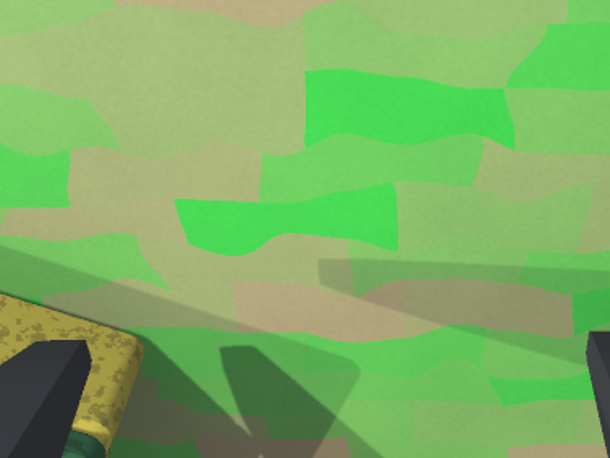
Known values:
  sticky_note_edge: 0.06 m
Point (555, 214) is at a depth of 0.13 m.
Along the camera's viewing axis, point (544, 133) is 0.122 m out.
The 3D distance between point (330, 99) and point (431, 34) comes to 0.018 m.
